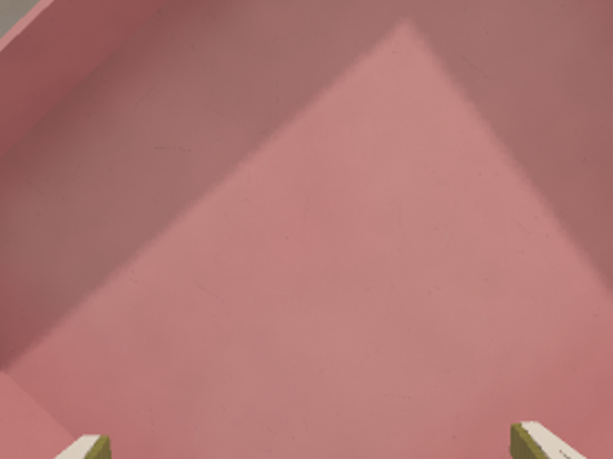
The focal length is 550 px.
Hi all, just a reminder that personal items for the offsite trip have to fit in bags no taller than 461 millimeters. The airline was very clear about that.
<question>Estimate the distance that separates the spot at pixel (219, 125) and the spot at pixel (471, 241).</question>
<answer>107 millimeters</answer>
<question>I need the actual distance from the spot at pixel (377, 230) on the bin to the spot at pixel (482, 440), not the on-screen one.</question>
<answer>103 millimeters</answer>
